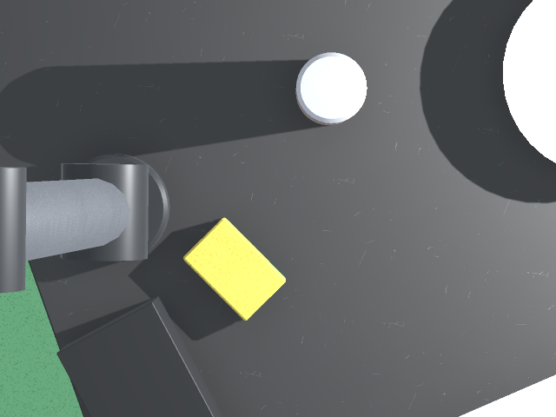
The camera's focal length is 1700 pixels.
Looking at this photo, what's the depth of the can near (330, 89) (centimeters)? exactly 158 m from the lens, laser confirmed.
Roughly 158 cm. The 158 m figure must have the wrong number or unit.

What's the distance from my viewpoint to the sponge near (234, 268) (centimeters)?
168 cm.

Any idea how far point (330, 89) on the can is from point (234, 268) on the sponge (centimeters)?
22 cm.

